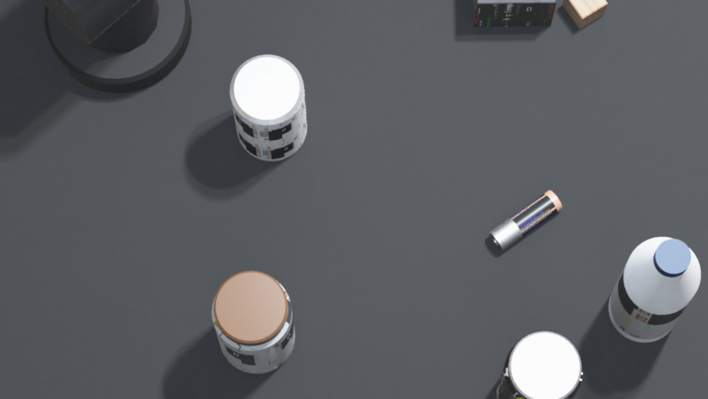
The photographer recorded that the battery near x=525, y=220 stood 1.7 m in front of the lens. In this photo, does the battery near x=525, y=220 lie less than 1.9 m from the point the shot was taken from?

yes

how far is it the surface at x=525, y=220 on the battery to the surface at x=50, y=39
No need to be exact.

approximately 0.4 m

